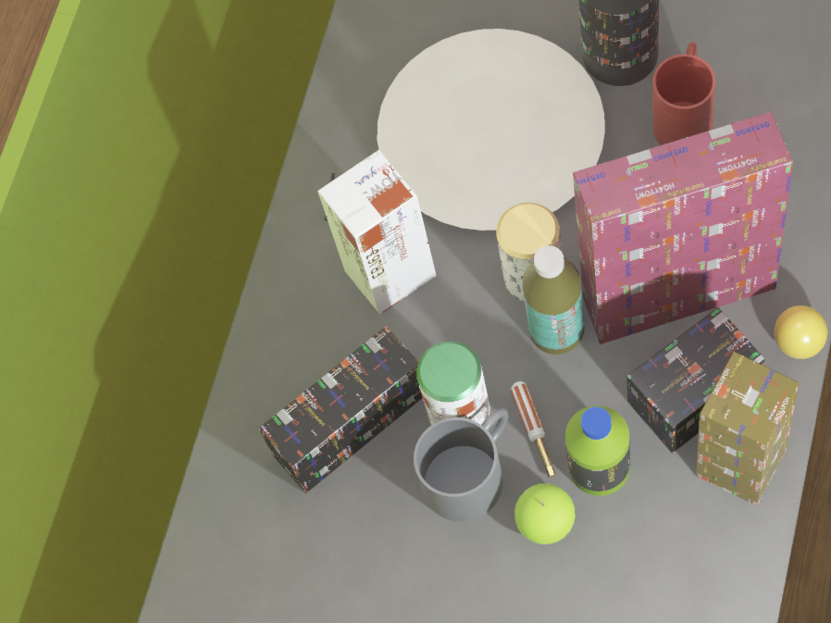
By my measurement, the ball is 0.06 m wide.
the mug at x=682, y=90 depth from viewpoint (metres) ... 2.51
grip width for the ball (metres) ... 0.06
